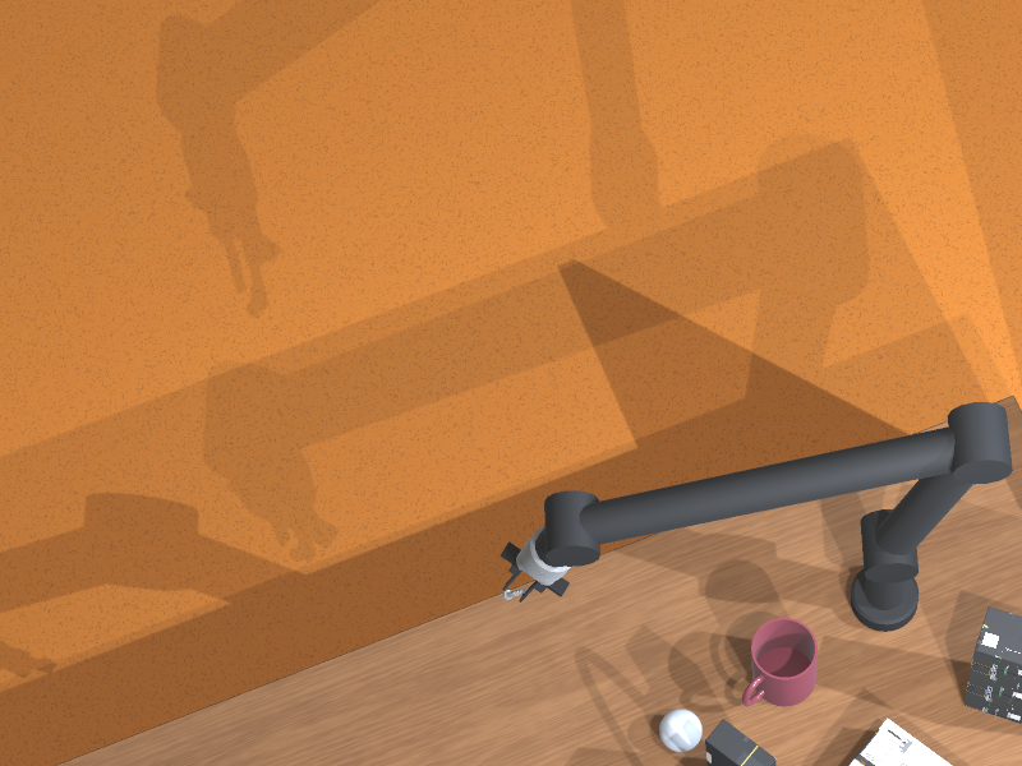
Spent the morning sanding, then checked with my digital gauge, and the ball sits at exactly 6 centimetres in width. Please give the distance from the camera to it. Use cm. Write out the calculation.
Real size ≈ 6.0 cm (from the question)
Opposite edges: (666, 715), (696, 745)
Apparent size = √((696 − 666)² + (745 − 715)²) = 42 px
Focal length ≈ 2500 px
Depth = focal length × real size / apparent size = 2500 × 6.0 / 42 = 357.1 cm
